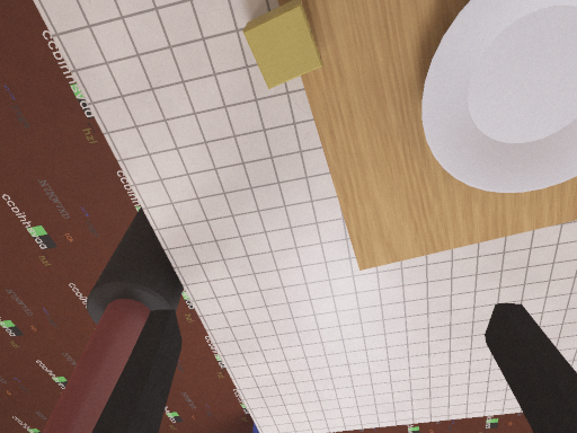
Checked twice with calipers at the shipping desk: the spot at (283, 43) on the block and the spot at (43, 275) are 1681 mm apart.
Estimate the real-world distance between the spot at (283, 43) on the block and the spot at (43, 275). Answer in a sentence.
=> The direct distance between the spot at (283, 43) on the block and the spot at (43, 275) works out to 1681 mm.
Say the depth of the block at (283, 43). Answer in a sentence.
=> The range from the camera to the block at (283, 43) is 269 mm.
